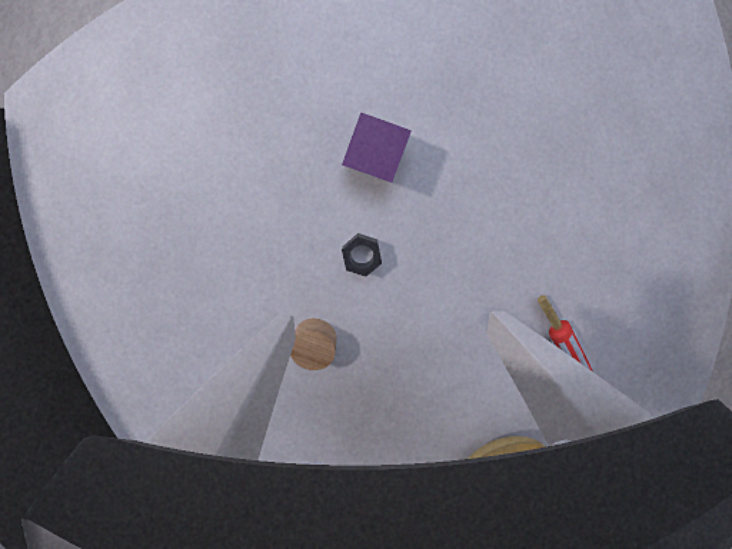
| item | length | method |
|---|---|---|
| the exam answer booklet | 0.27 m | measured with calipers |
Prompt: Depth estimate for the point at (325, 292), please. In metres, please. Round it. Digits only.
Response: 0.26

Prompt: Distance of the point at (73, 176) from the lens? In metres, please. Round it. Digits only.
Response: 0.23

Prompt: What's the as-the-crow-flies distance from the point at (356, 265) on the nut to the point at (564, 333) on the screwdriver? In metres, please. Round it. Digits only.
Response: 0.18

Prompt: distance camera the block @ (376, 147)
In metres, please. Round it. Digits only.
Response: 0.2

